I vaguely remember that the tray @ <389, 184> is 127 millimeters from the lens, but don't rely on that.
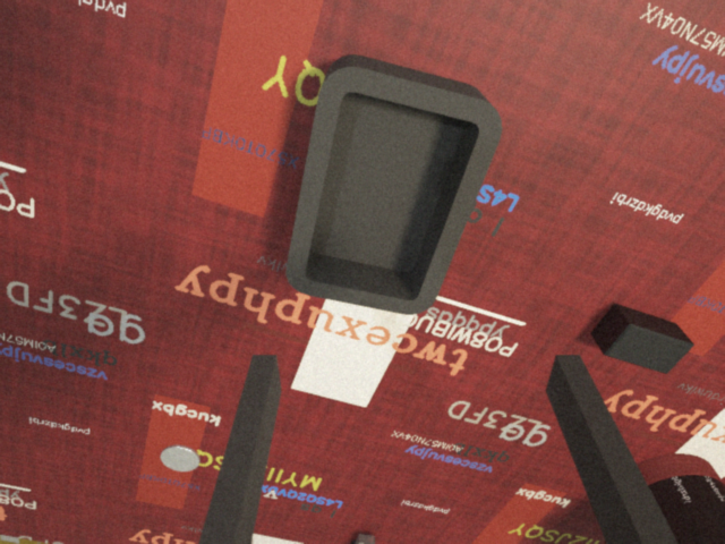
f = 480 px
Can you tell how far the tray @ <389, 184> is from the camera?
Somewhere near 202 millimeters.
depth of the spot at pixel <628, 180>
Around 204 millimeters.
